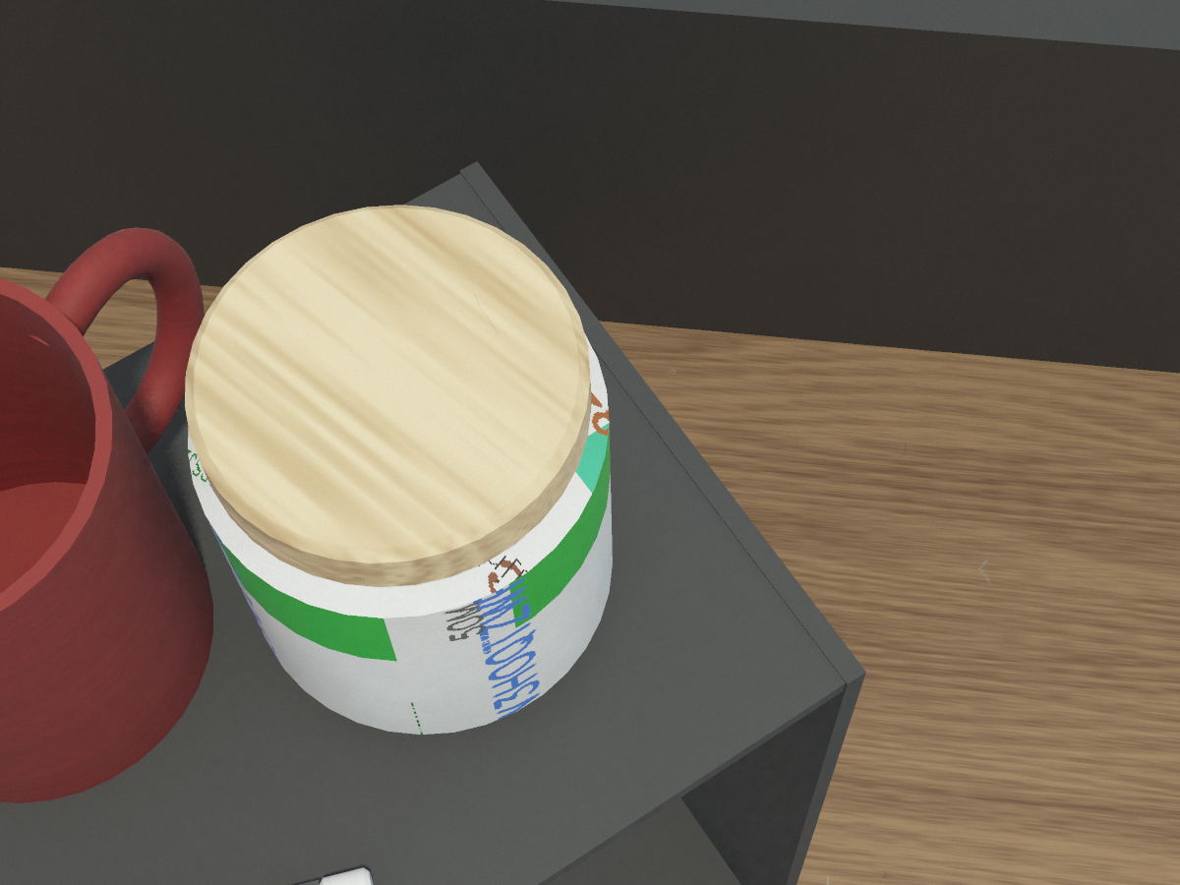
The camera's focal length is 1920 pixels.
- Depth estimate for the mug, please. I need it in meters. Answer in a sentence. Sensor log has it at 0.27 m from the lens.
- The depth is 0.27 m.
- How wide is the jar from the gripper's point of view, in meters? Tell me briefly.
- 0.059 m
